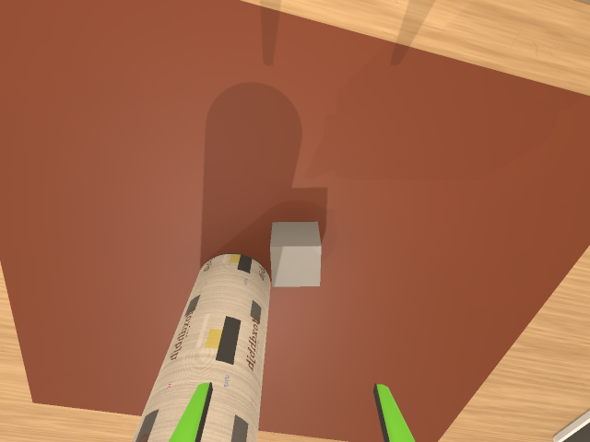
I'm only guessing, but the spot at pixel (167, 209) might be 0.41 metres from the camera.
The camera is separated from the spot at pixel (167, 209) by 0.22 metres.
